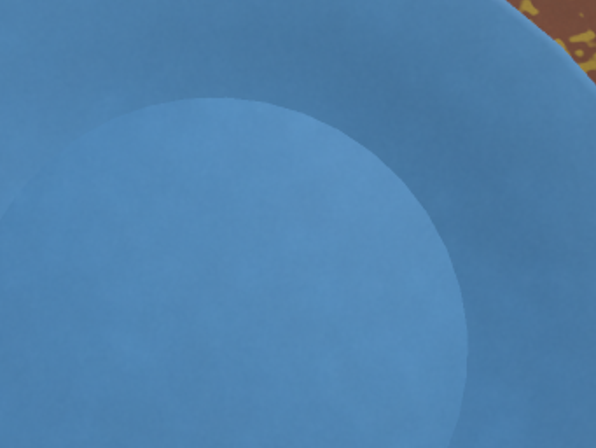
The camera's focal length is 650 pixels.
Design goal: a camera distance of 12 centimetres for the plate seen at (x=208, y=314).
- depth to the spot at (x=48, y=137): 17 centimetres
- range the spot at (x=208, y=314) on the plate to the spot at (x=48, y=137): 6 centimetres
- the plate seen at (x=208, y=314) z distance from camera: 16 centimetres
